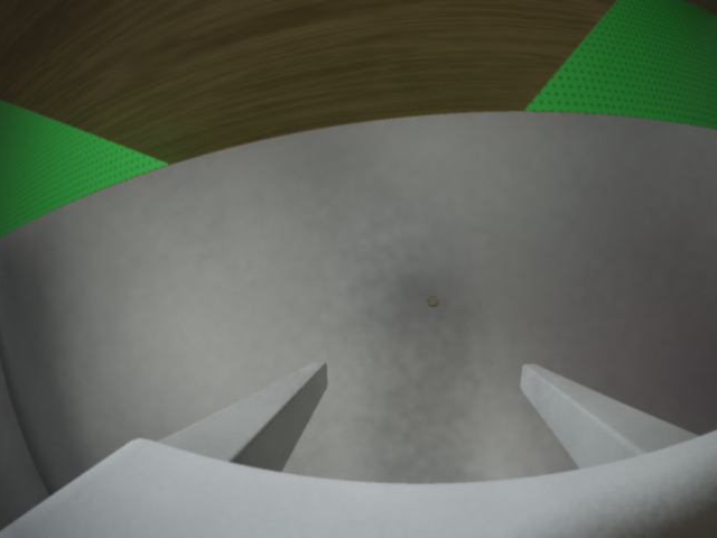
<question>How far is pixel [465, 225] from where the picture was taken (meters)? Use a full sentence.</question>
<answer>The range from the camera to pixel [465, 225] is 0.295 metres.</answer>
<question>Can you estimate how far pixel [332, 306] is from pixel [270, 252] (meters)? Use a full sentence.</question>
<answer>Pixel [270, 252] and pixel [332, 306] are 0.078 metres apart.</answer>
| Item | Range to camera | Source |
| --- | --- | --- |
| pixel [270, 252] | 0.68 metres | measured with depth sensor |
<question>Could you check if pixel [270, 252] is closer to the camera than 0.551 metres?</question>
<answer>No.</answer>
